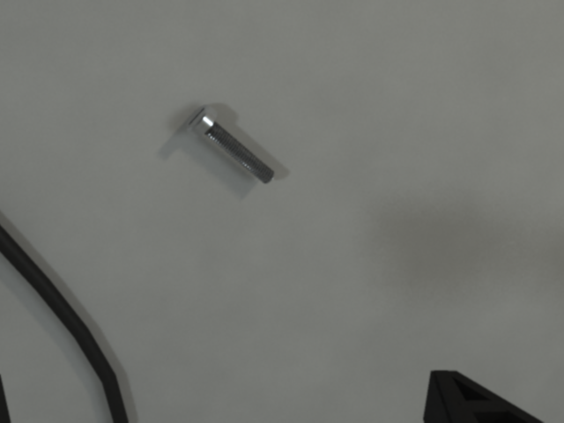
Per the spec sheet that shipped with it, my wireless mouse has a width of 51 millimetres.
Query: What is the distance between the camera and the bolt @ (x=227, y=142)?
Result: The depth of the bolt @ (x=227, y=142) is 235 millimetres.
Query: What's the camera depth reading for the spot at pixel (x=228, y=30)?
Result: The depth of the spot at pixel (x=228, y=30) is 226 millimetres.
